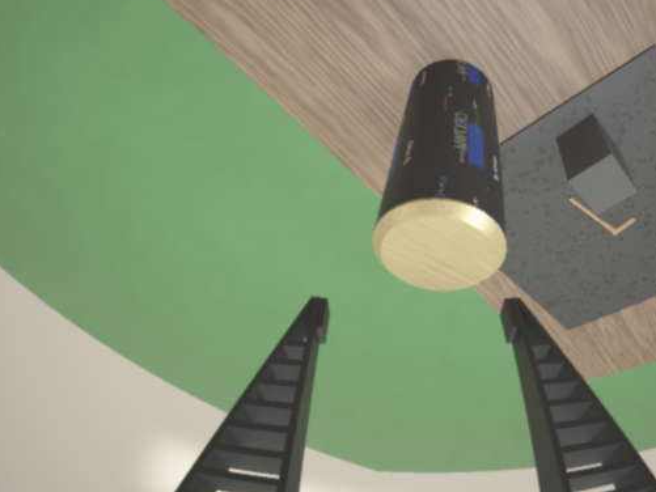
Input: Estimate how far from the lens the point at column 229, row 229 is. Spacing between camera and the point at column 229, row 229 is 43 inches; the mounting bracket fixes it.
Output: 43 inches
